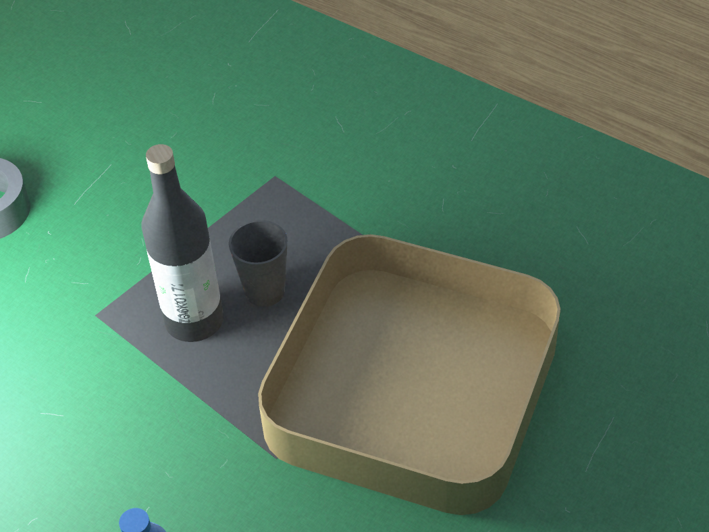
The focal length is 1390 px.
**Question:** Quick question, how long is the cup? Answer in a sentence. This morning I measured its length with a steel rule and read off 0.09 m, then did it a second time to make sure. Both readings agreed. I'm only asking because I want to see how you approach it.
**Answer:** The overall length of the cup works out to 0.09 m.

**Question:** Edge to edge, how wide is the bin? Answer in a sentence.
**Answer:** The physical width of the bin comes out to 0.26 m.

